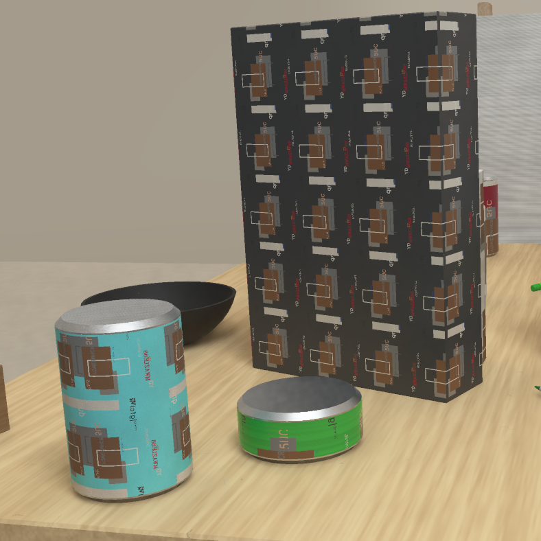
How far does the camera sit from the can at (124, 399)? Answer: 22 inches.
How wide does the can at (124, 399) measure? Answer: 3 inches.
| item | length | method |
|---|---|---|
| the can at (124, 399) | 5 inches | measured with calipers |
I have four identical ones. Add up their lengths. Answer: 20 inches.
